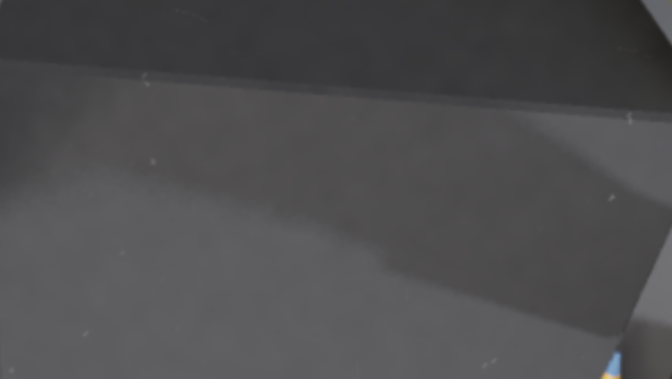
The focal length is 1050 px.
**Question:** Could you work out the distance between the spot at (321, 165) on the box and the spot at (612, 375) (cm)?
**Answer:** 14.6 centimeters

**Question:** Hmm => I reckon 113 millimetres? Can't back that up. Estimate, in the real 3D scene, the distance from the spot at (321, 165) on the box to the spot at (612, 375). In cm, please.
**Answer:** 14.6 centimeters

